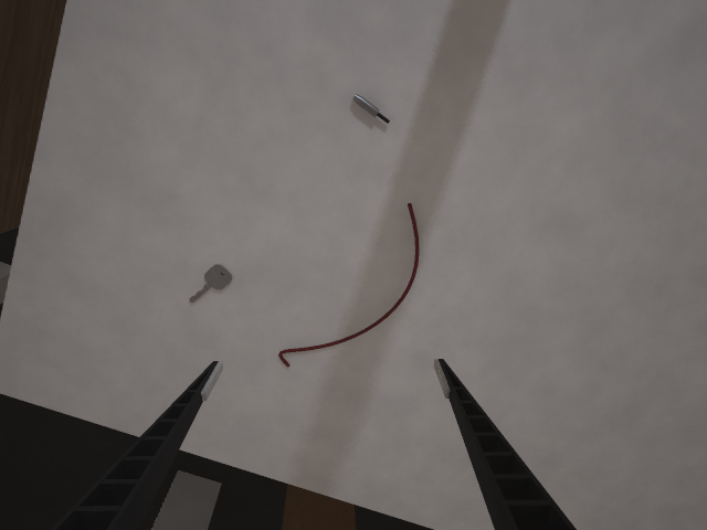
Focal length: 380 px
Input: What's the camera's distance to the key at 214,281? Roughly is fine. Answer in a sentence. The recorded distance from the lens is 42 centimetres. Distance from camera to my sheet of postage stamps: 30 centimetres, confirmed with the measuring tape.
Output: The range from the camera to the key at 214,281 is 42 centimetres.
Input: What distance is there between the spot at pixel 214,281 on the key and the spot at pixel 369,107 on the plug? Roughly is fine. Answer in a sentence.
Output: The segment joining the spot at pixel 214,281 on the key and the spot at pixel 369,107 on the plug has a length of 24 centimetres.
